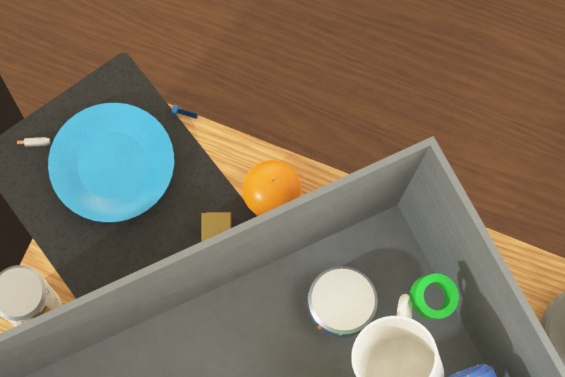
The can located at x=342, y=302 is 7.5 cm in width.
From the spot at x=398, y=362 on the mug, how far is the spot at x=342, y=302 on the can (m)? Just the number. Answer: 0.095
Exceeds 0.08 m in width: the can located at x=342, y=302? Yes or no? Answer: no
